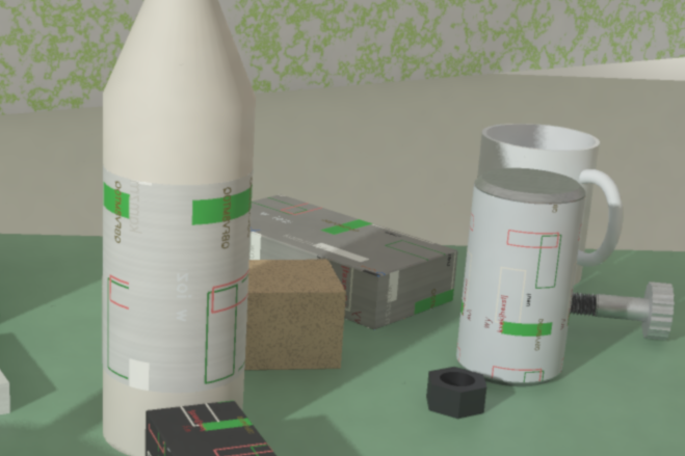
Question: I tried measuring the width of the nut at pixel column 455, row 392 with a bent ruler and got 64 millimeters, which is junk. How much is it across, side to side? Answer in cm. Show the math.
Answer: Depth ≈ 73.8 cm
Edges: (427, 390), (485, 395)
Size in pixels = sqrt((485 - 427)^2 + (395 - 390)^2) = 58 px
Focal length ≈ 1290 px
Physical size = depth * size in pixels / focal length = 73.8 * 58 / 1290 = 3.3 cm
